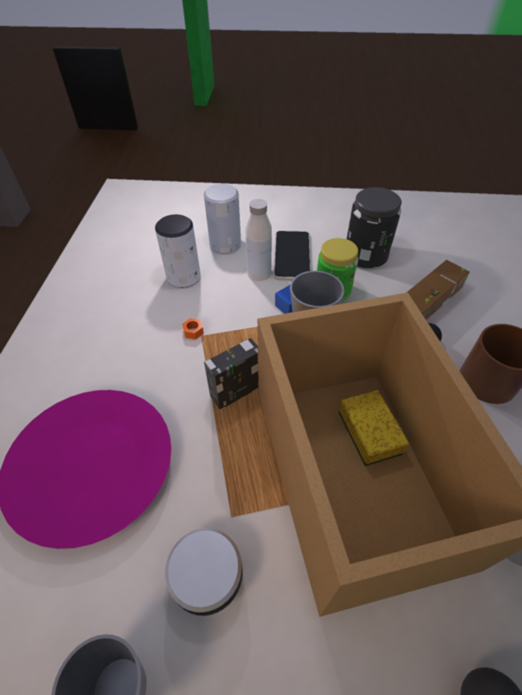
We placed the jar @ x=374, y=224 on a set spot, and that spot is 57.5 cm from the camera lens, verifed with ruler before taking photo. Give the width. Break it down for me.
Distance from the camera ≈ 57.5 cm (as stated)
Edge pixels: (349, 223), (395, 232)
Size in pixels = √((395 - 349)² + (232 - 223)²) = 47 px
Focal length ≈ 430 px
Actual size = distance from the camera × size in pixels / focal length = 57.5 × 47 / 430 = 6.3 cm
